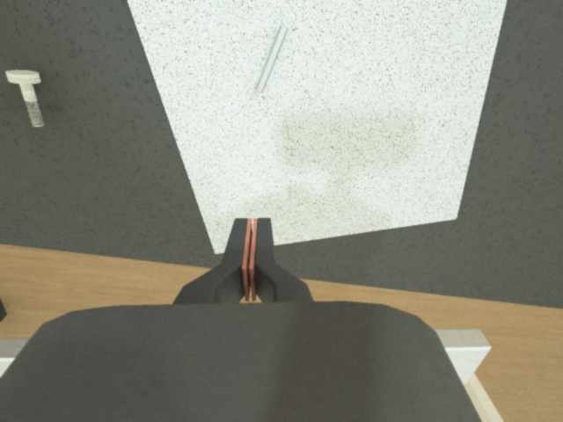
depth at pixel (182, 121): 31.8 cm
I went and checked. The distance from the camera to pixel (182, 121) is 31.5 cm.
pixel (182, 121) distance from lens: 31.5 cm
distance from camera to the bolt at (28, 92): 27.8 cm
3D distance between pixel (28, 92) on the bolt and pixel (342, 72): 30.6 cm
